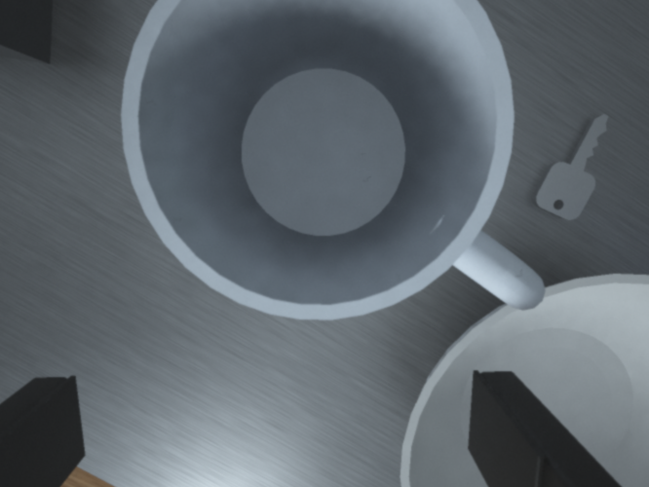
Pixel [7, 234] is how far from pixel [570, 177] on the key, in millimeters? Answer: 227
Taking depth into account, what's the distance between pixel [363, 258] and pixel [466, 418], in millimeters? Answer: 110
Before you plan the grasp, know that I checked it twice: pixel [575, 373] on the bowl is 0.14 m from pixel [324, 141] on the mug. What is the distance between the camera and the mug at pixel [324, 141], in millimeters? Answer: 160
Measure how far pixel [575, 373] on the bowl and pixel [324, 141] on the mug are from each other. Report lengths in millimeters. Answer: 140
